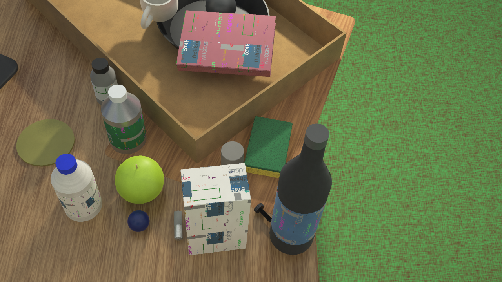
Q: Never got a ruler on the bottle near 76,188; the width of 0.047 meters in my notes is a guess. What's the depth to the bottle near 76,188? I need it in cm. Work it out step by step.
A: Real size: about 6.2 cm
Endpoints: (57, 195), (94, 178)
Size in pixels = sqrt((94 - 57)^2 + (195 - 178)^2) = 41 px
Focal length: about 560 px
Distance = focal length * real size / size in pixels = 560 * 6.2 / 41 = 84.7 cm
